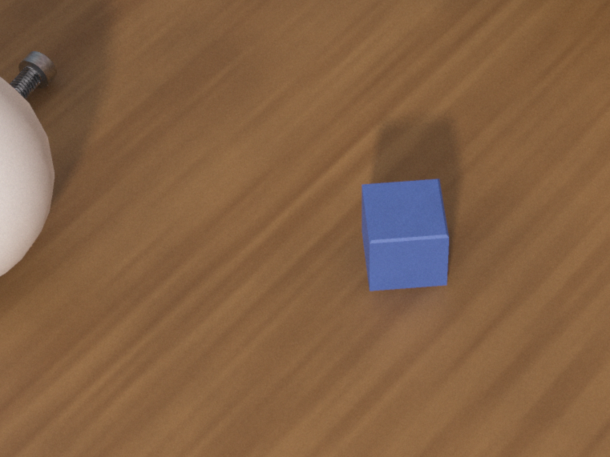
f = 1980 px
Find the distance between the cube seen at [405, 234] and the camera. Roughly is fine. about 47 cm
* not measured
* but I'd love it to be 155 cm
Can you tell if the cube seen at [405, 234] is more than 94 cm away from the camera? no
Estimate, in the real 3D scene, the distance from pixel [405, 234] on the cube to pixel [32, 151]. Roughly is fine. about 9 cm
